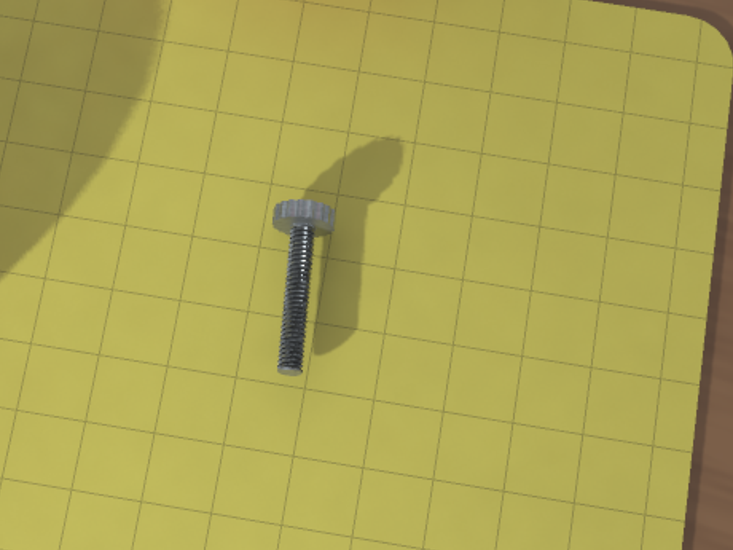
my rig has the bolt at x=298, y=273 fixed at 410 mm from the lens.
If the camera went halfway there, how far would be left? 205 mm
